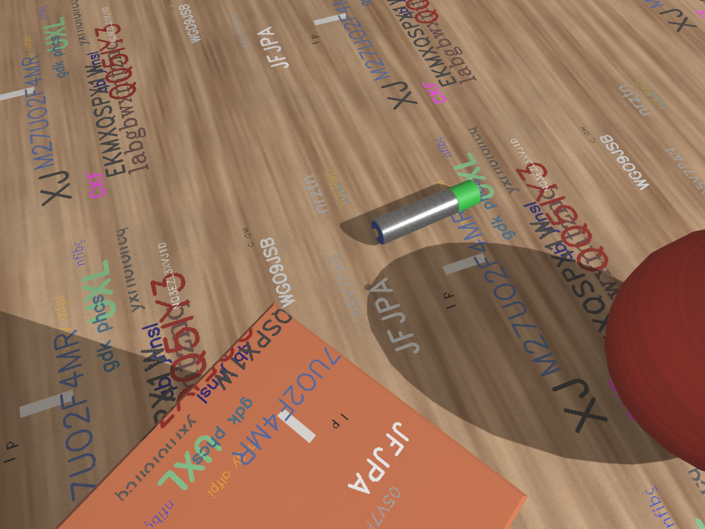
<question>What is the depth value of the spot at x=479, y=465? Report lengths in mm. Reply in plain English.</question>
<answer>104 millimetres, roughly.</answer>
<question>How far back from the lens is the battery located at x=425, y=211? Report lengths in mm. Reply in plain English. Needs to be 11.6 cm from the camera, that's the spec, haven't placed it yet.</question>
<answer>Around 217 millimetres.</answer>
